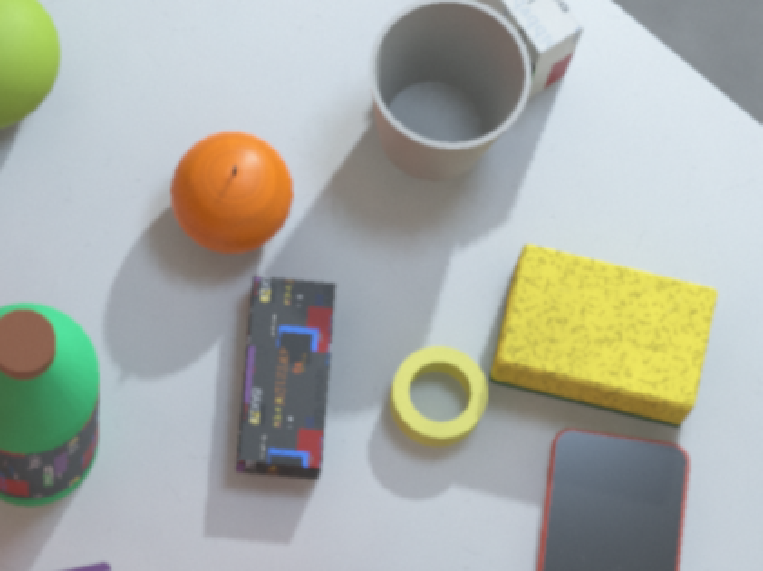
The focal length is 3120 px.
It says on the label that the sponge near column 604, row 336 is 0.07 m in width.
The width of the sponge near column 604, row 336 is 0.07 m.
